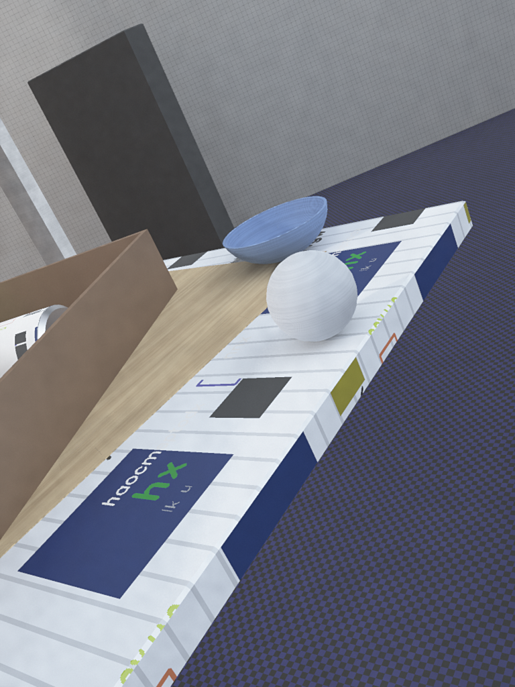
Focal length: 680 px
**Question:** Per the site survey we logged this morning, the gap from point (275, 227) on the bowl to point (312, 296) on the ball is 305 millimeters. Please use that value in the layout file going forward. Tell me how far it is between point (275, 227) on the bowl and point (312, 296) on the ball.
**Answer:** 305 millimeters

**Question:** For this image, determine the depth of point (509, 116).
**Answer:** 3165 millimeters

